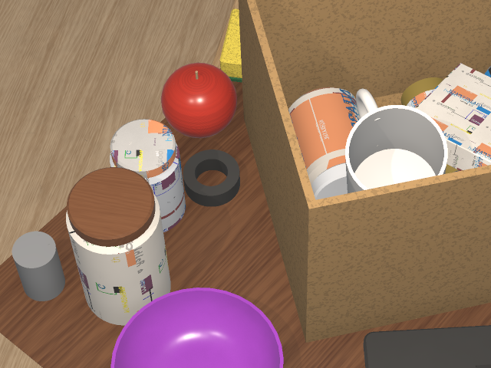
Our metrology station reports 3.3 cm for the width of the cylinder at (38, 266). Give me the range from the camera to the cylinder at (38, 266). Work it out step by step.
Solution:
Actual span = 3.3 cm (from the question)
Opposite edges: (18, 273), (59, 259)
Span in the image = sqrt((59 - 18)**2 + (273 - 259)**2) = 43 px
Focal length ~ 1310 px
Depth = focal length * actual span / span in the image = 1310 * 3.3 / 43 = 100.5 cm
